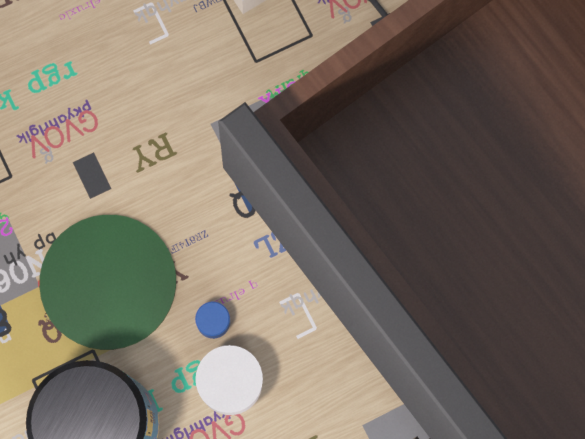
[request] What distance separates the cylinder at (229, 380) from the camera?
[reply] It's roughly 82.9 cm from the lens.
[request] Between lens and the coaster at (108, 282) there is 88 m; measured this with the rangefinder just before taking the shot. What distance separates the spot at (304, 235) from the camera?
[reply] Roughly 43.3 cm.
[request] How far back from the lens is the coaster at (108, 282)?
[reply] About 88 cm, going by the photo. Is 88 m a typo?
